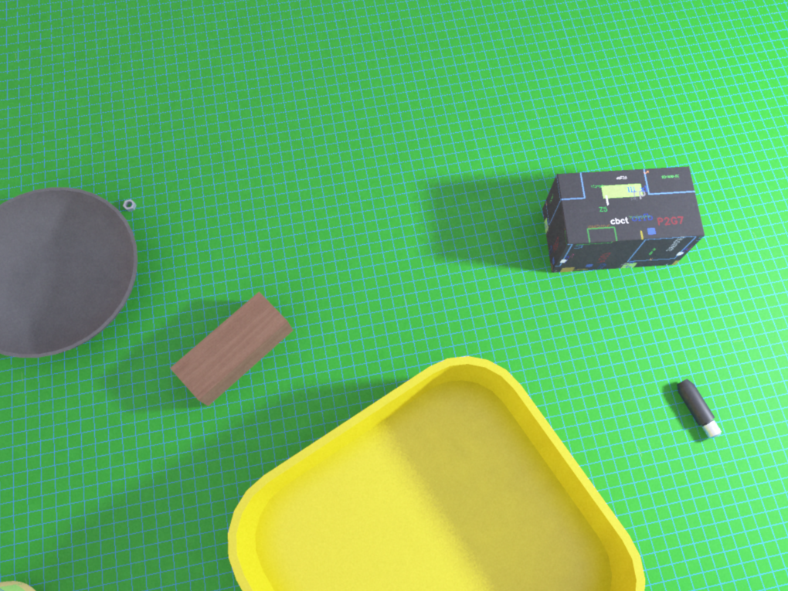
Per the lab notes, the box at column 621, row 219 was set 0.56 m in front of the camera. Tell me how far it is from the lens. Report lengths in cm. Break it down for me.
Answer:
Depth ≈ 56.0 cm, as given
Answer: 56.0 cm
